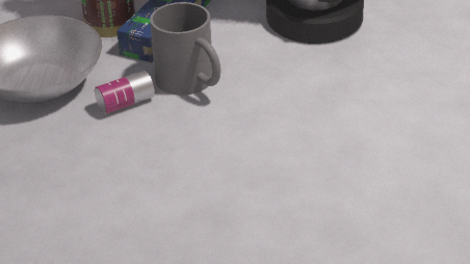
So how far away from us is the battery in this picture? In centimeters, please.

117.6 cm

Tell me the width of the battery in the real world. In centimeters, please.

3.2 cm

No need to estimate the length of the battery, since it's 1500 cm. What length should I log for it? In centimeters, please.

That 1500 cm doesn't fit this picture. I'd estimate 6.6 cm.

